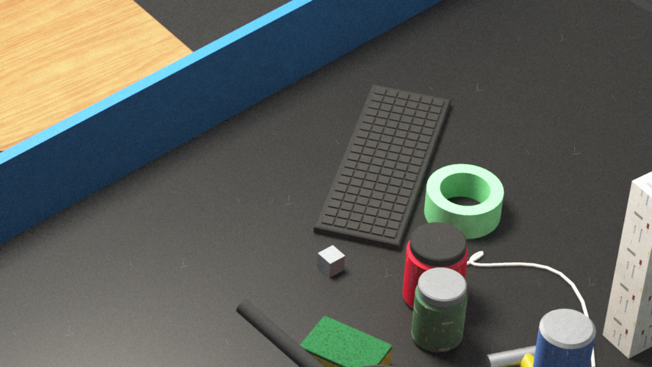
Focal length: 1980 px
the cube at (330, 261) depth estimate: 2.86 m
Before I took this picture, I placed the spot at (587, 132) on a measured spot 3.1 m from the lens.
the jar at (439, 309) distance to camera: 2.67 m
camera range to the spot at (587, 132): 3.1 m
